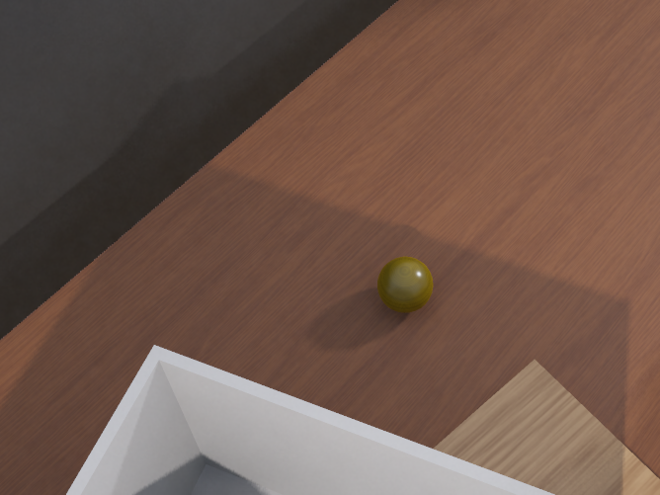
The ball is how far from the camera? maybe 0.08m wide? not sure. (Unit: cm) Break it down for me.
True size ≈ 4.1 cm
Endpoints: (377, 285), (432, 285)
Size in pixels = 432 − 377 = 55 px
Focal length ≈ 1030 px
Depth = focal length × true size ÷ size in pixels = 1030 × 4.1 ÷ 55 = 76.8 cm
